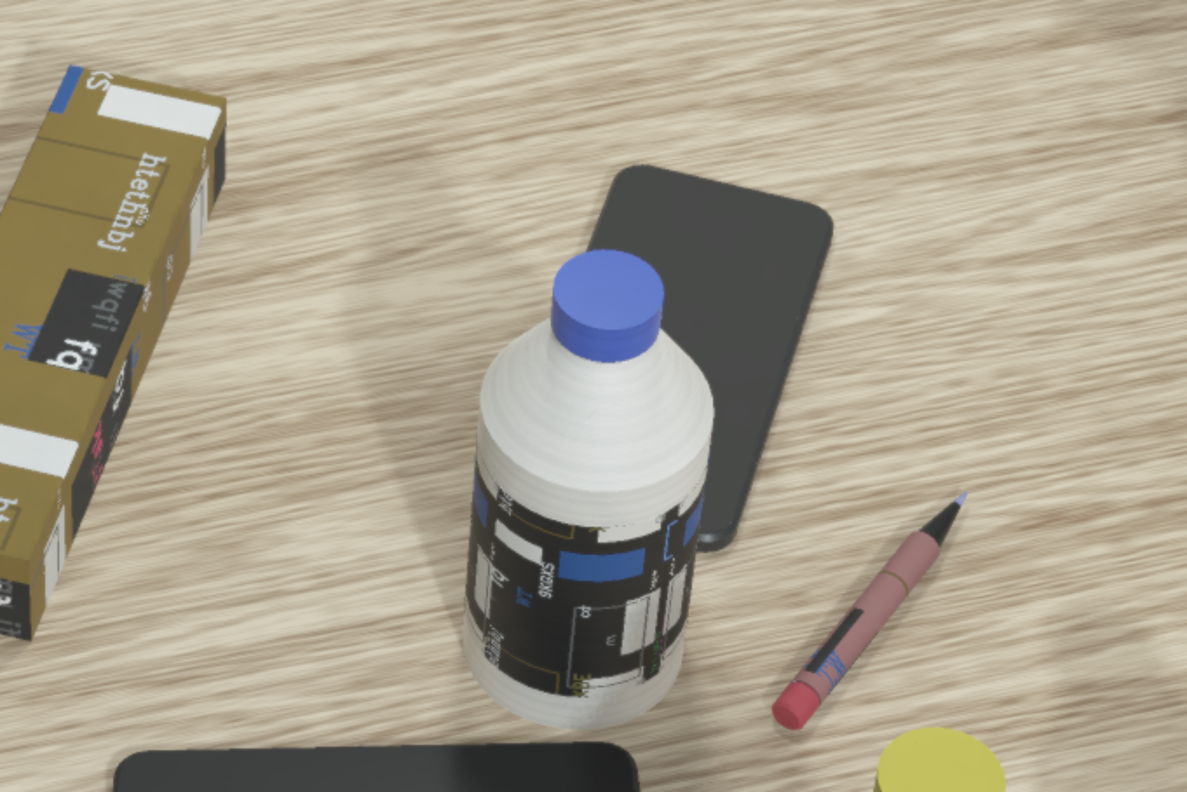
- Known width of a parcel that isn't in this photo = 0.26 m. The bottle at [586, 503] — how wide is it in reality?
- 0.06 m
